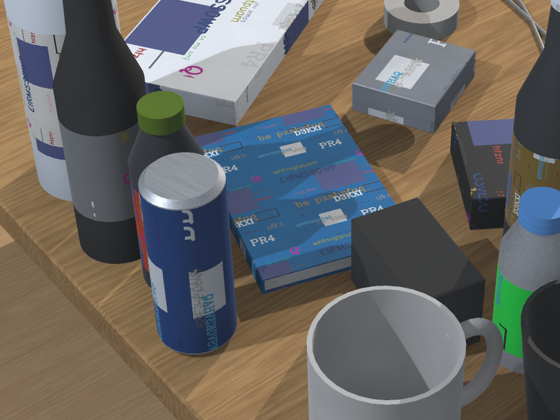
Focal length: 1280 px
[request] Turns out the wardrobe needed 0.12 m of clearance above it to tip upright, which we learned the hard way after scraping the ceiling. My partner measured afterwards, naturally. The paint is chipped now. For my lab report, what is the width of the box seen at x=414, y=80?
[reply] Around 0.081 m.
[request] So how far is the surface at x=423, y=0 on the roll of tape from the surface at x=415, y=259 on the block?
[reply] Around 0.392 m.
